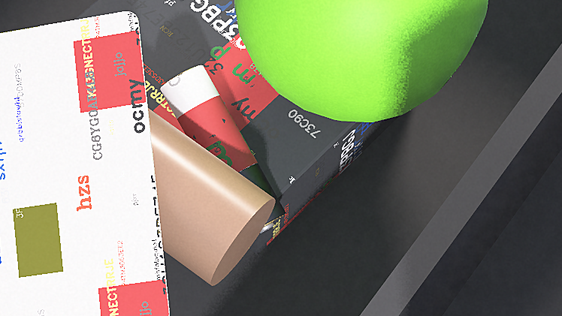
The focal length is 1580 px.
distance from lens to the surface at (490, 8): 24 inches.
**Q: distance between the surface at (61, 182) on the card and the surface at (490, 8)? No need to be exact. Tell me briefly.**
Straight line: 8 inches.

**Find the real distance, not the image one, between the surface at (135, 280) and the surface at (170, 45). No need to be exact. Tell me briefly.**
4 inches

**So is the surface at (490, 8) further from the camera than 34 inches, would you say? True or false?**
false

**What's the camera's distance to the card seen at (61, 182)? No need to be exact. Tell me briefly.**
Depth: 19 inches.

